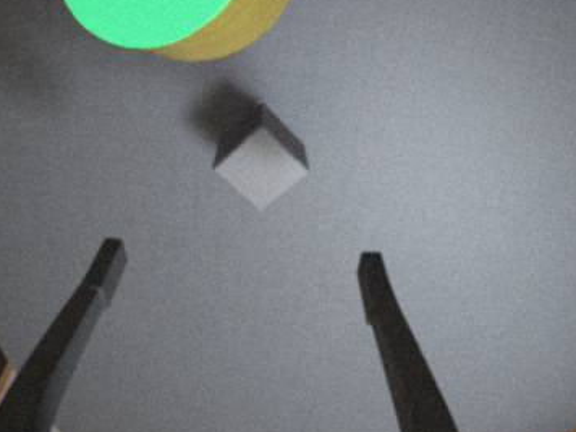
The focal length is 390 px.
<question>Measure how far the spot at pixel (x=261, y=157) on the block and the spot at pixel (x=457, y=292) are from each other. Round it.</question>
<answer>0.21 metres.</answer>
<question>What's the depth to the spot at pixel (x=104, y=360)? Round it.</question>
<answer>0.33 metres.</answer>
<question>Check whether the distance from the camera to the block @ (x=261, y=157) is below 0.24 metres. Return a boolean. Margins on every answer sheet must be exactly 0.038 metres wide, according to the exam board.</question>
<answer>True.</answer>
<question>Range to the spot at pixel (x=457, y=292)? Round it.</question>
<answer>0.29 metres.</answer>
